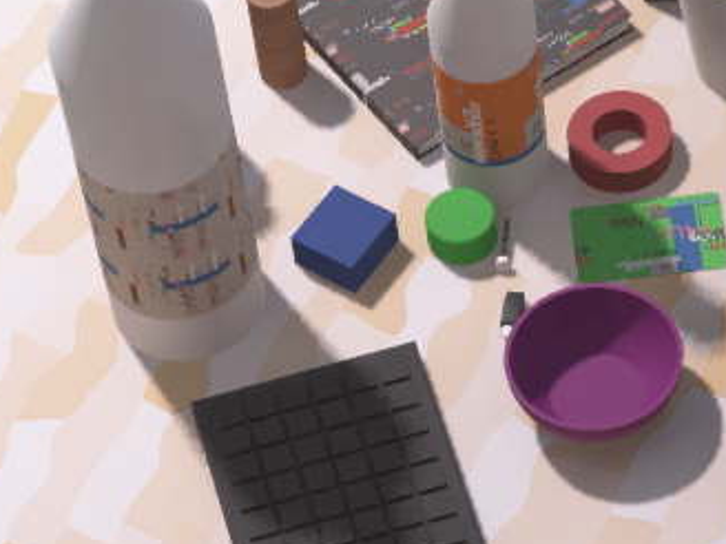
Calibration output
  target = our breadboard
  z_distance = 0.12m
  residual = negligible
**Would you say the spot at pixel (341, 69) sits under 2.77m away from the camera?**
yes

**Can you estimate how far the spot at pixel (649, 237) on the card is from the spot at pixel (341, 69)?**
0.22m

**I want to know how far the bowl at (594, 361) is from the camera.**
2.25m

